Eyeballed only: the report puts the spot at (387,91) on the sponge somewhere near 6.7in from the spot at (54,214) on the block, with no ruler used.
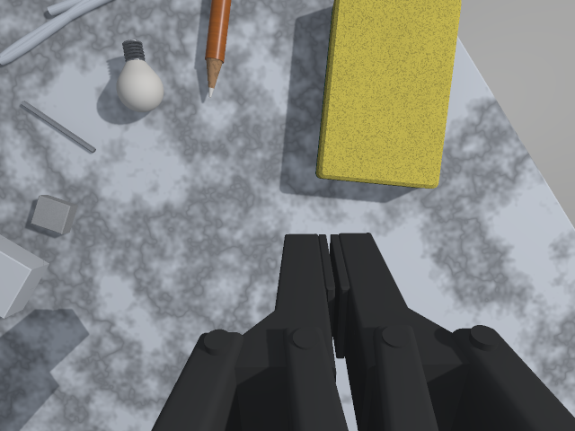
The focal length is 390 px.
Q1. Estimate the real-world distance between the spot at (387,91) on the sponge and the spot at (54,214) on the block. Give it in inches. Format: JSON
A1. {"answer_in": 8.7}

